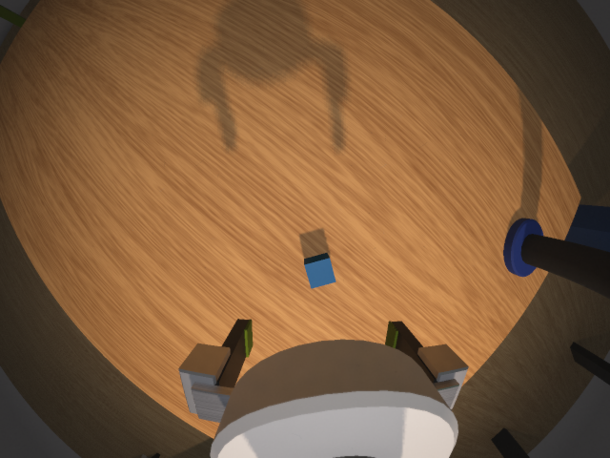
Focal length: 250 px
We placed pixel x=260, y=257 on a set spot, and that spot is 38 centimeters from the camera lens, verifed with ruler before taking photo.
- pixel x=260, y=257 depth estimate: 38 centimeters
